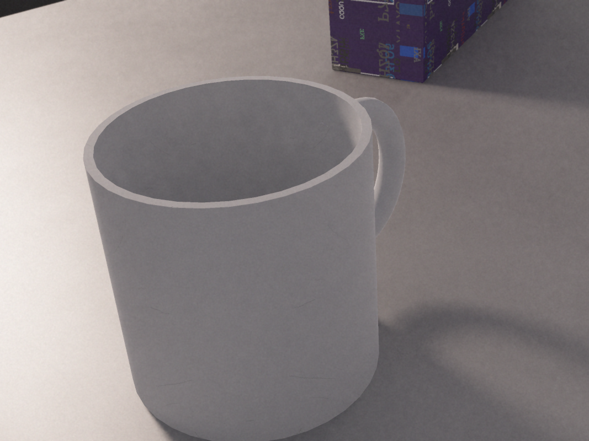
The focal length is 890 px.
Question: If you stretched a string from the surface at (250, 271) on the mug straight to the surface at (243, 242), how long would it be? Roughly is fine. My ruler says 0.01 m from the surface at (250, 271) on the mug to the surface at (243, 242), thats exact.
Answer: 0.01 m

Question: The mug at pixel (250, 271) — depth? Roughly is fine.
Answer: 0.25 m

